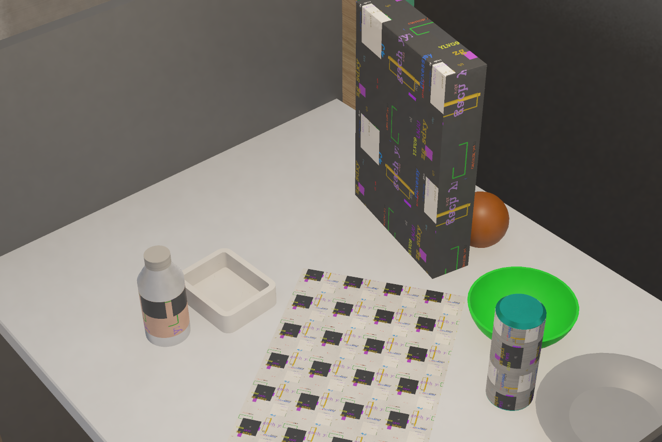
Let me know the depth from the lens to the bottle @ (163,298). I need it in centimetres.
122cm
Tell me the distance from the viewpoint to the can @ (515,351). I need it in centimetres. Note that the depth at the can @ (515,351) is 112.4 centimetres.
112.4cm
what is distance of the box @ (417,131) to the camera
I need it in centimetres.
126.8cm
